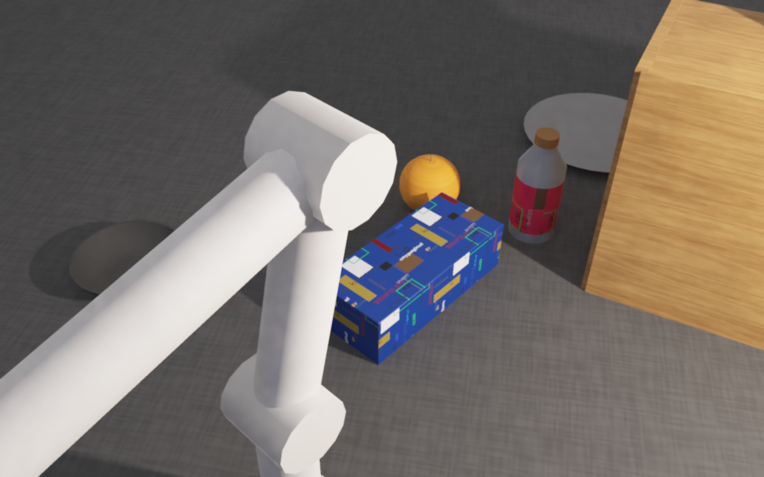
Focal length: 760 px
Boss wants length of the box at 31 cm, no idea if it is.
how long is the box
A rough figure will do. 24 cm.
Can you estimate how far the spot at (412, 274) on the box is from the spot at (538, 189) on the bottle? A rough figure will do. 21 cm.
